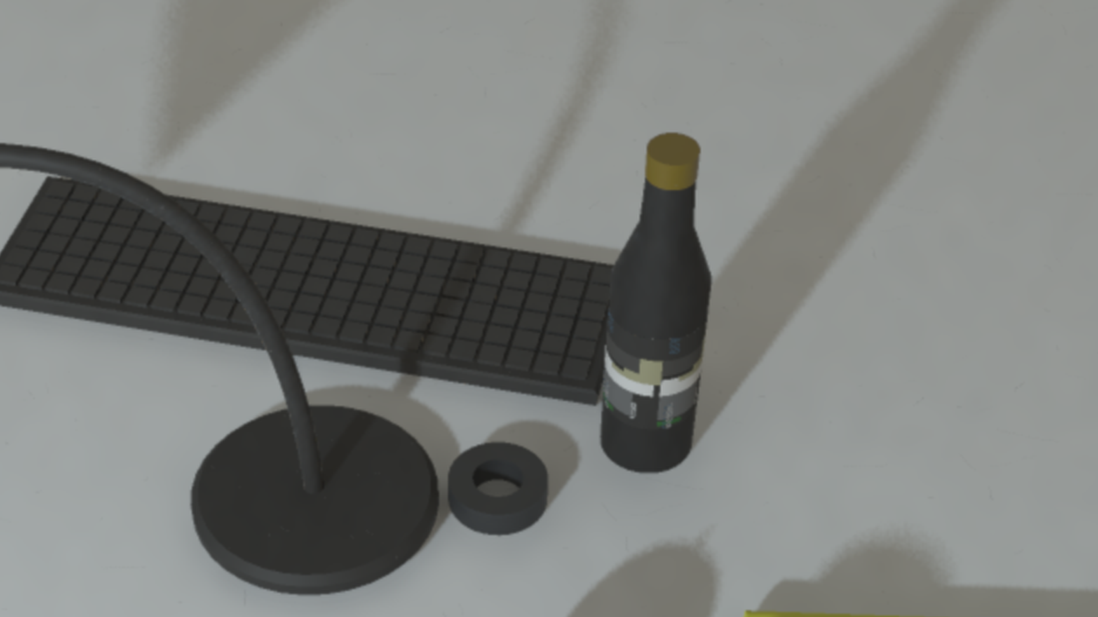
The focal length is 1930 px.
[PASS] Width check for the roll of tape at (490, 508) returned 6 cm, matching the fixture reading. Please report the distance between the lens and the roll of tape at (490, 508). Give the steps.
Real size ~ 6.0 cm (from the question)
Edge pixels: (448, 488), (546, 488)
Size in pixels = 546 - 448 = 98 px
Depth = focal length * real size / size in pixels = 1930 * 6.0 / 98 = 118.2 cm
